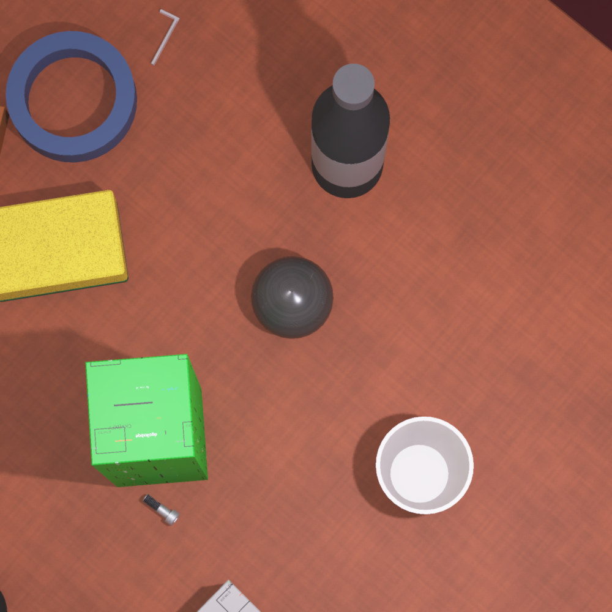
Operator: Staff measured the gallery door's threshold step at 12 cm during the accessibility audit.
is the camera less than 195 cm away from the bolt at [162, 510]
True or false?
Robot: True
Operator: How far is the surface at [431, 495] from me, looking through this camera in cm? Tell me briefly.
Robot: 156 cm from the camera.
